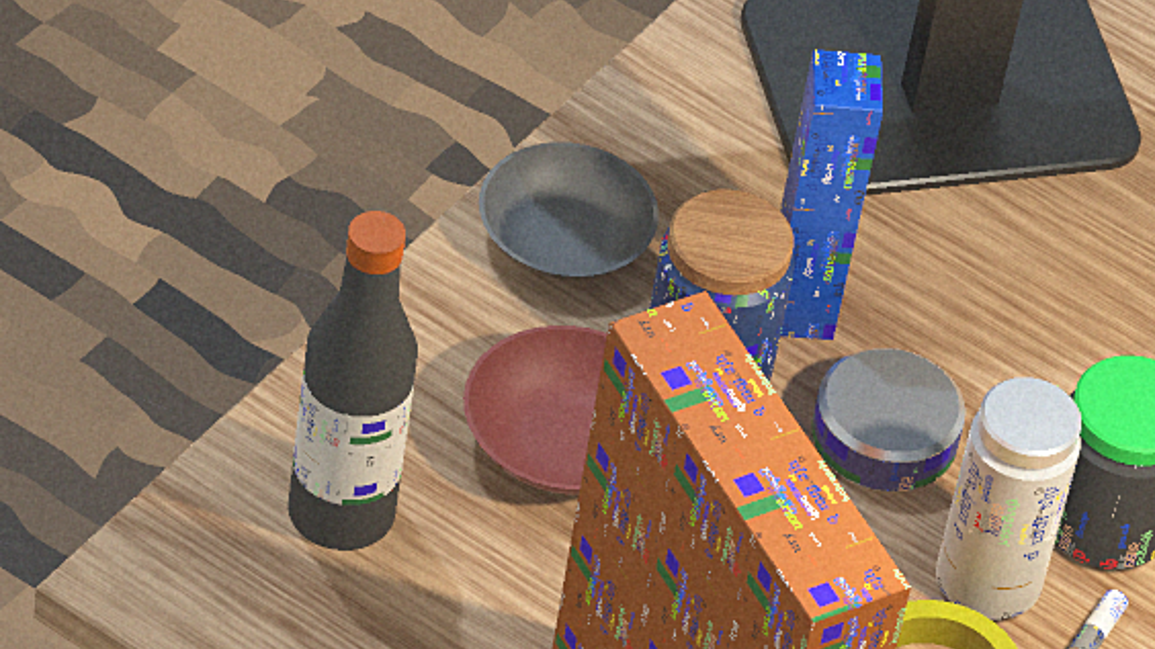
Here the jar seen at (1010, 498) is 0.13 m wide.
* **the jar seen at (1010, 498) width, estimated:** 0.13 m.
